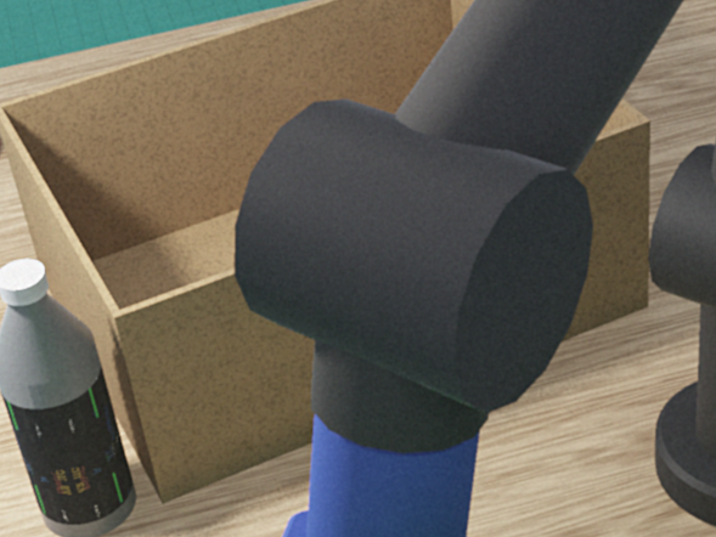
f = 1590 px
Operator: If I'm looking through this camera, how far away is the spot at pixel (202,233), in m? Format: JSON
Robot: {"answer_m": 1.353}
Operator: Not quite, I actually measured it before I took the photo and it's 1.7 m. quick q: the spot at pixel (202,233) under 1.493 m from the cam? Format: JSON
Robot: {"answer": false}
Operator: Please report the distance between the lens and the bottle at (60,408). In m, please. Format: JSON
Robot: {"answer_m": 1.28}
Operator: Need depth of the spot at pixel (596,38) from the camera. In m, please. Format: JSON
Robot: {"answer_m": 0.787}
